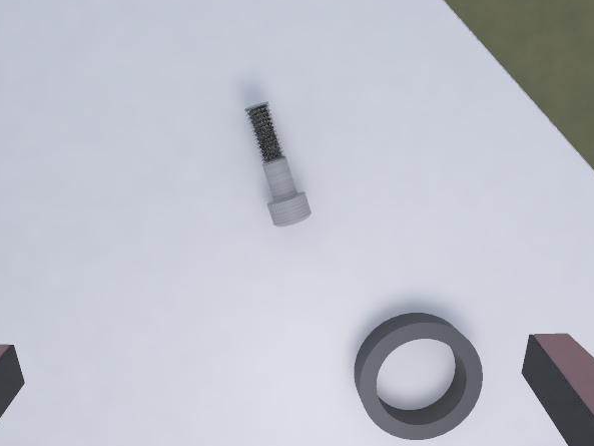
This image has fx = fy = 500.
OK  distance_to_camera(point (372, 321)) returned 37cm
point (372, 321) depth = 37cm
